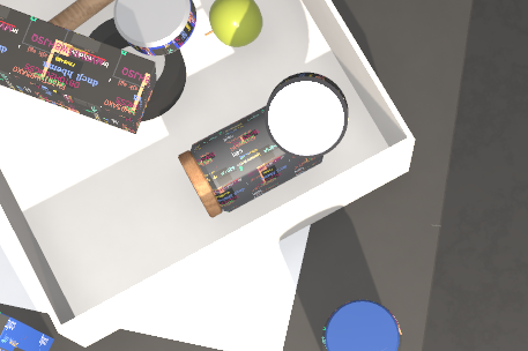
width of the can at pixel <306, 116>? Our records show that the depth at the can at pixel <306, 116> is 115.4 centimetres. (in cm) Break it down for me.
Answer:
Distance from the camera = 115.4 cm (your figure)
Edges: (265, 115), (348, 115)
Apparent span = 348 − 265 = 83 px
Focal length ≈ 1140 px
True span = distance from the camera × apparent span ÷ focal length = 115.4 × 83 ÷ 1140 = 8.4 cm
